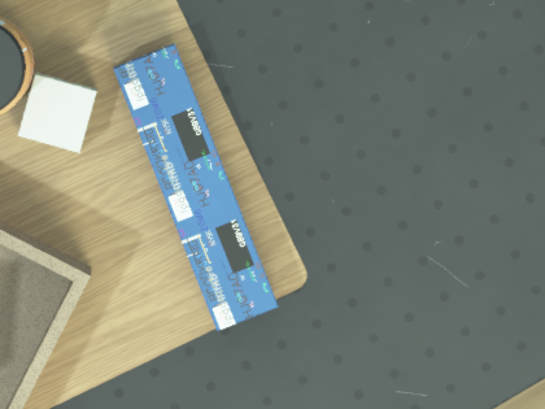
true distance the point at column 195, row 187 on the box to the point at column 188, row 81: 0.2 ft.
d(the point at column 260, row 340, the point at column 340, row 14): 0.7 ft.
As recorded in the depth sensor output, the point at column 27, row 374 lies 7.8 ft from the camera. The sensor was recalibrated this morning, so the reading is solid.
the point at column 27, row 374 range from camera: 7.8 ft.
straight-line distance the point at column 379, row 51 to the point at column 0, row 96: 0.9 ft.
